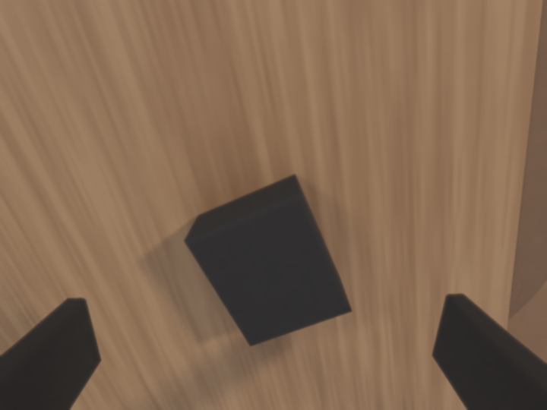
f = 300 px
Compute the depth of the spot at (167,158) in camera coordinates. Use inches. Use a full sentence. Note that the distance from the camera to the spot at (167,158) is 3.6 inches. The camera is separated from the spot at (167,158) by 3.6 inches.
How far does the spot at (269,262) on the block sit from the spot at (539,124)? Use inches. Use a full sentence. The spot at (269,262) on the block and the spot at (539,124) are 3.6 inches apart.
